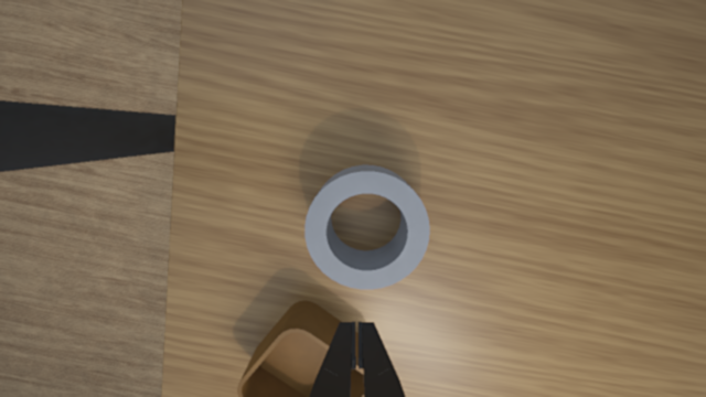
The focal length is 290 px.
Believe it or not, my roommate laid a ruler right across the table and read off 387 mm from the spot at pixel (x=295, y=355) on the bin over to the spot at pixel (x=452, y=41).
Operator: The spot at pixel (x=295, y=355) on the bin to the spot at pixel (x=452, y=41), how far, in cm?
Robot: Between the spot at pixel (x=295, y=355) on the bin and the spot at pixel (x=452, y=41), the distance is 38.7 cm.
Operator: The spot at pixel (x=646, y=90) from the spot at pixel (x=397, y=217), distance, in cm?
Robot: A straight line from the spot at pixel (x=646, y=90) to the spot at pixel (x=397, y=217) would be 26.9 cm long.
